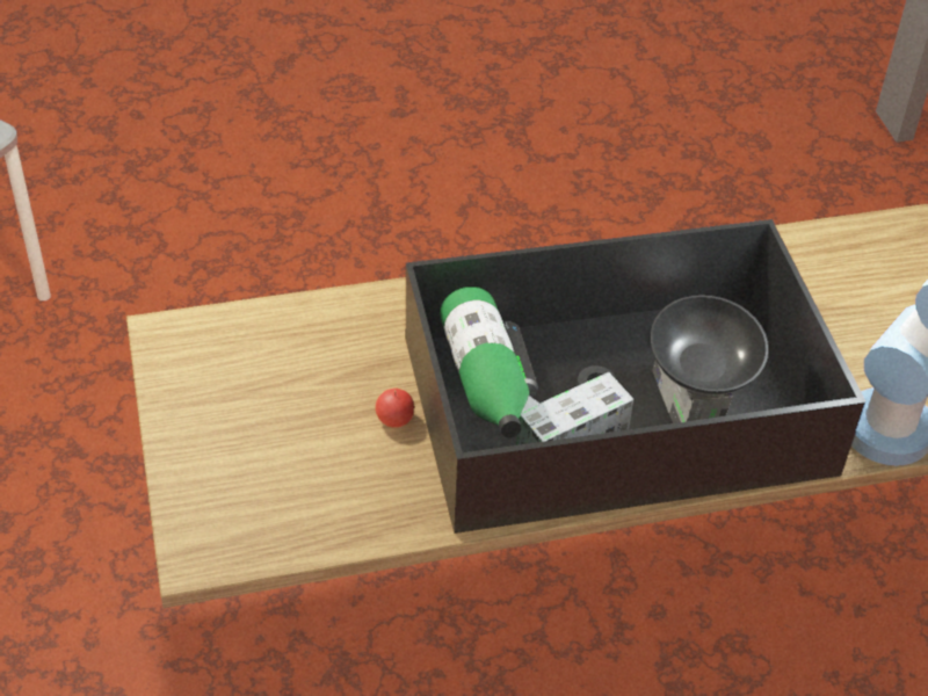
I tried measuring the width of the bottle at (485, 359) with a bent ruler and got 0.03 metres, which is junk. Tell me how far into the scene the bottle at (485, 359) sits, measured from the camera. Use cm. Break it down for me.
Real size: about 8.4 cm
Opposite edges: (460, 373), (513, 352)
Size in the image = sqrt((513 - 460)^2 + (373 - 352)^2) = 57 px
Focal length: about 1550 px
Distance = focal length * real size / size in the image = 1550 * 8.4 / 57 = 228.4 cm
